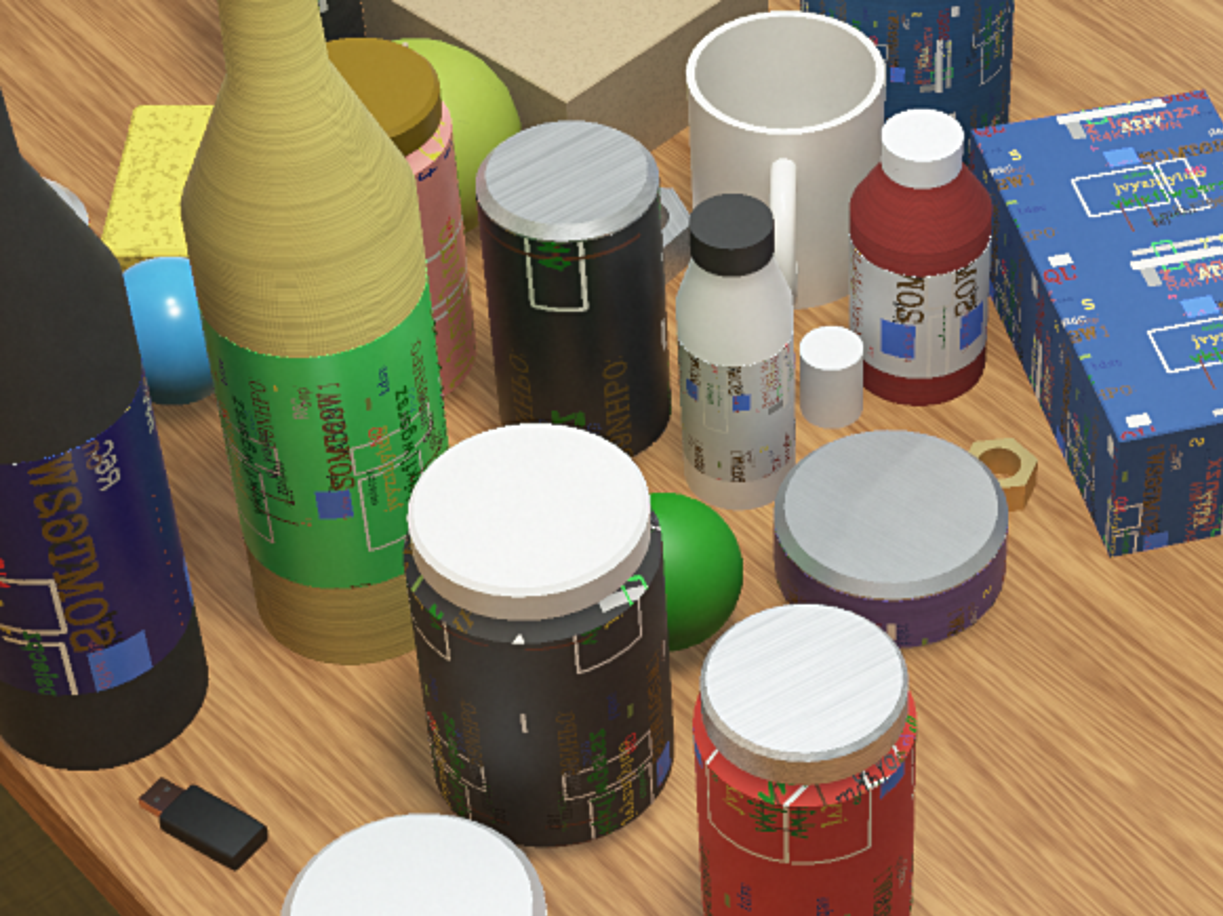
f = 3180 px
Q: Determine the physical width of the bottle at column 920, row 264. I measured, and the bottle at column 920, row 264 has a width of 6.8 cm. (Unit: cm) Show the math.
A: Real size = 6.8 cm (from the question)
There's nothing to calculate: the width is 6.8 cm.
